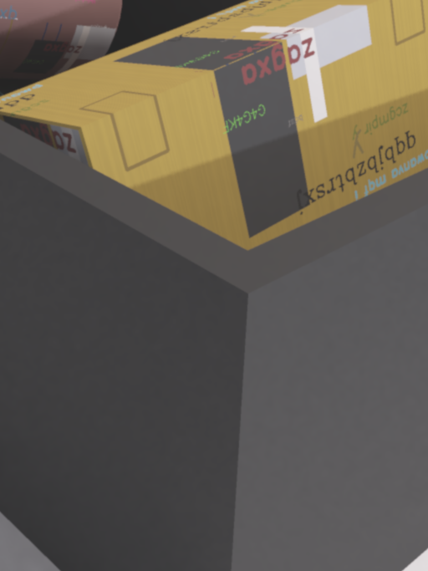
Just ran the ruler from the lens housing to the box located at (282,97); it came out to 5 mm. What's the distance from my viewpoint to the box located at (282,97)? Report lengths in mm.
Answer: 5 mm can't be right. It looks like about 323 mm.
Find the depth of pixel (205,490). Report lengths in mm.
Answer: 251 mm
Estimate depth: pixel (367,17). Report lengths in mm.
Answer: 339 mm
